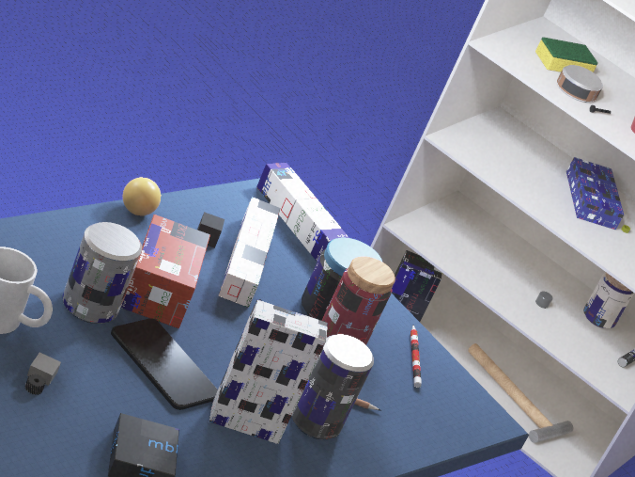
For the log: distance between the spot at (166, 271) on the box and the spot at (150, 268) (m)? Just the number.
0.02
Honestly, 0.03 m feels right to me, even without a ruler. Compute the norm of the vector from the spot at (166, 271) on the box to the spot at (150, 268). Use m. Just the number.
0.02
